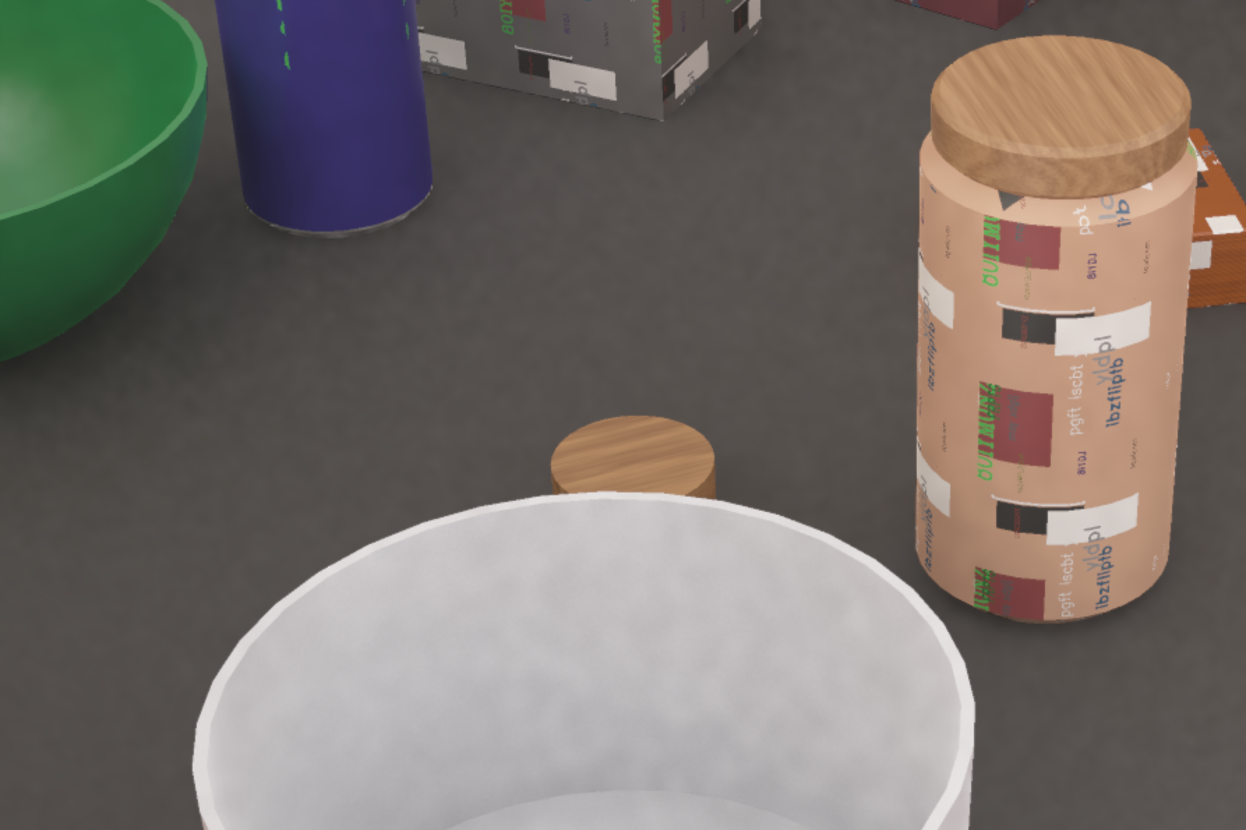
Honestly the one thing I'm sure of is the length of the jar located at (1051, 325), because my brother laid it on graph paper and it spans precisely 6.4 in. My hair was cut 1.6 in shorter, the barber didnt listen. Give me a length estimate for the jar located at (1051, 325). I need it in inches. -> 6.4 in
